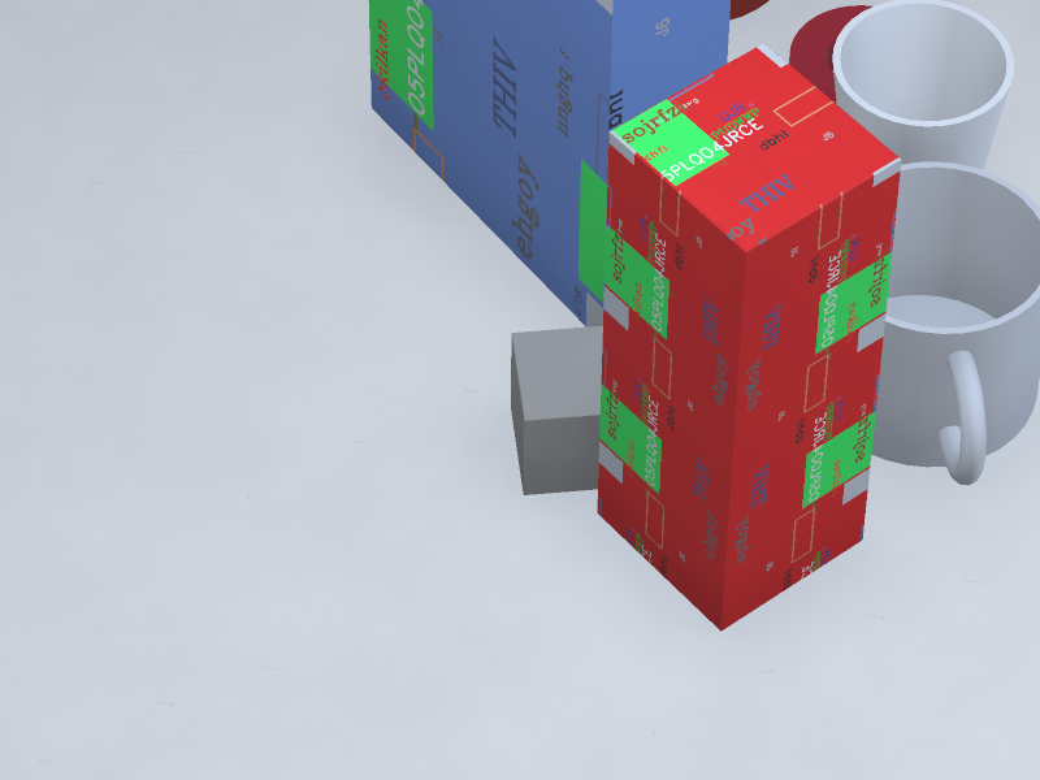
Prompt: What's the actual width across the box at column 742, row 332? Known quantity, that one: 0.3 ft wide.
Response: 0.3 ft

